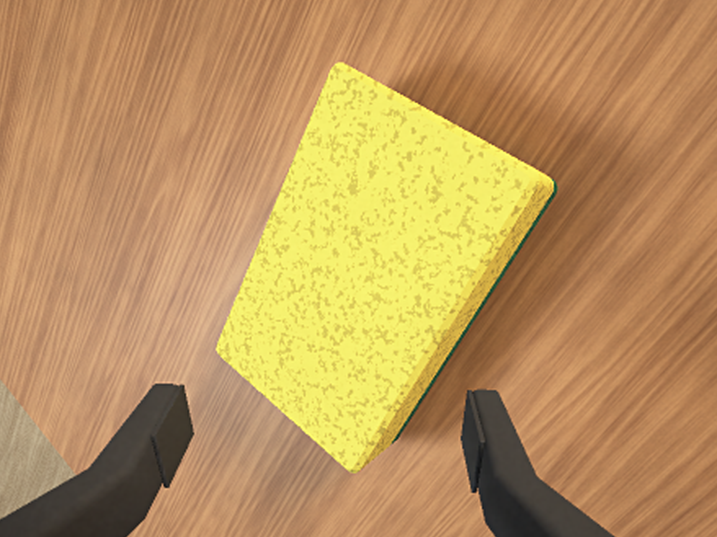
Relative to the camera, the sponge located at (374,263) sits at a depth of 15 cm.
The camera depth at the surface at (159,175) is 24.1 cm.
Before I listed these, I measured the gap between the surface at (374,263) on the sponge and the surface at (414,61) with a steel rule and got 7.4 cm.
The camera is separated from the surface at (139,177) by 25.1 cm.
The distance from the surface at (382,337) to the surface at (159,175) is 15.1 cm.
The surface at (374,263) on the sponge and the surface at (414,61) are 7.4 cm apart.
